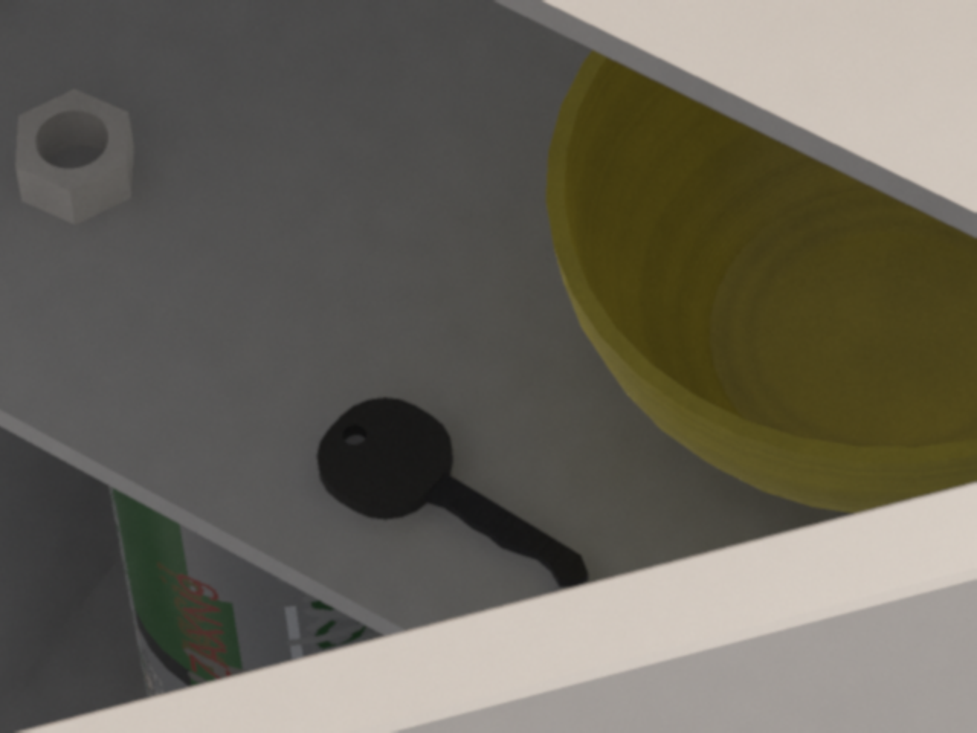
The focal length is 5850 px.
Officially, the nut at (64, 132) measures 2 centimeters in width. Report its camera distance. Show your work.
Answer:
True size ≈ 2.0 cm (from the question)
Edge pixels: (17, 154), (132, 159)
Size in pixels = √((132 - 17)² + (159 - 154)²) = 115 px
Distance = focal length × true size / size in pixels = 5850 × 2.0 / 115 = 101.7 cm
